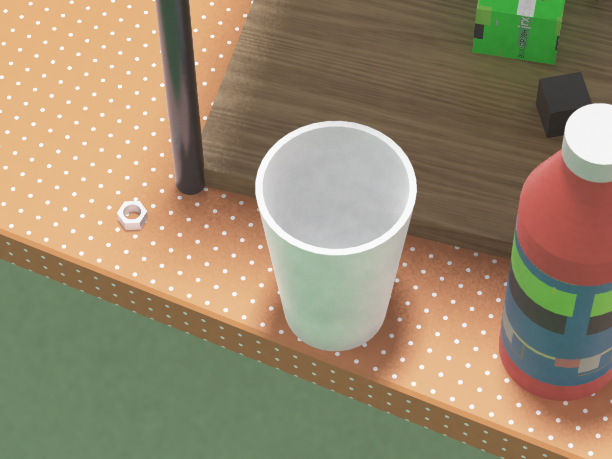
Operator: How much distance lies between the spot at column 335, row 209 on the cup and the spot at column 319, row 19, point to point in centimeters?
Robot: 14.1
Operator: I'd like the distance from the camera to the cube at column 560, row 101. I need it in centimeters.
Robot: 98.6
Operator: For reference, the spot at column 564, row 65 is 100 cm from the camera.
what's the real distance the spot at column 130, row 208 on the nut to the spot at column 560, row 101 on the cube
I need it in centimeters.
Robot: 21.4
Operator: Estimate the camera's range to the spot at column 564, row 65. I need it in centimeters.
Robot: 100
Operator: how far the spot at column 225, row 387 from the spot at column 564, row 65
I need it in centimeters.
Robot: 95.9
